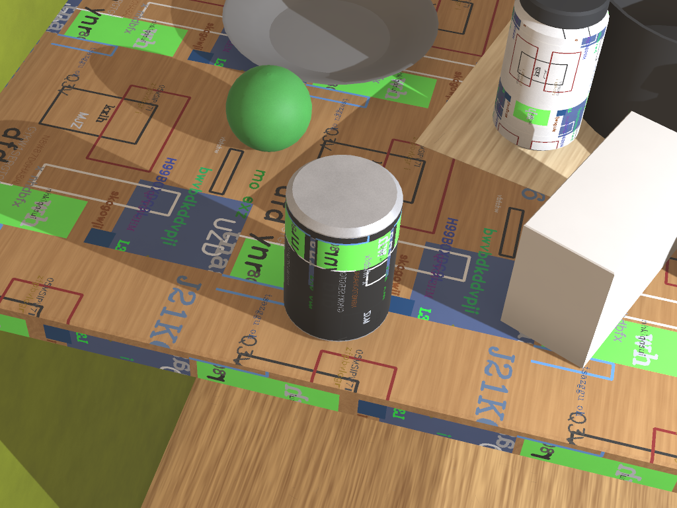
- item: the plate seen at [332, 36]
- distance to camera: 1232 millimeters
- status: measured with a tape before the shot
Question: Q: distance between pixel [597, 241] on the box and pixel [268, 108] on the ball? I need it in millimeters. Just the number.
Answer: 338

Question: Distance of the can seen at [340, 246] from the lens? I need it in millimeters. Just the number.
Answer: 863

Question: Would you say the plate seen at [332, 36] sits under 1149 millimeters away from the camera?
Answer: No.

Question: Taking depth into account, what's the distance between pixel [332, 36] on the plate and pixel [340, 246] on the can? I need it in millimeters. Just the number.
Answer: 435

